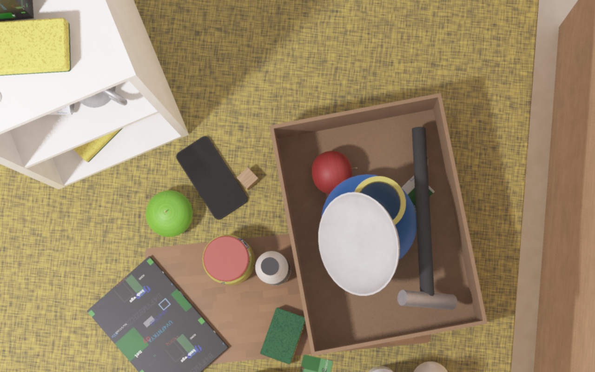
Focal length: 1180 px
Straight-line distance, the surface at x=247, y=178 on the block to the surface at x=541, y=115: 0.94 m.
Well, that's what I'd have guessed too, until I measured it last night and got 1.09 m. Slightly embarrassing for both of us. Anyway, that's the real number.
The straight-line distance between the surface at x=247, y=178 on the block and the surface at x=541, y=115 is 1.09 m.
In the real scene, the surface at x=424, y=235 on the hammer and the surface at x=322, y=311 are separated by 0.27 m, point to point.
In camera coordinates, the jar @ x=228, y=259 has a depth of 2.36 m.
